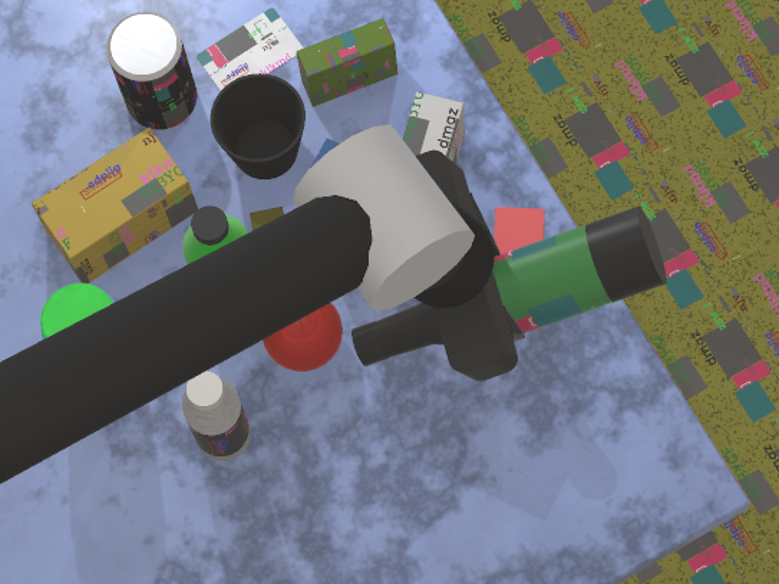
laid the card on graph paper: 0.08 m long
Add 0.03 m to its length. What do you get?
0.11 m

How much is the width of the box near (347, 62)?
0.08 m

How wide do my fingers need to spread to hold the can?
0.06 m

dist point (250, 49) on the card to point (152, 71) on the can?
0.15 m

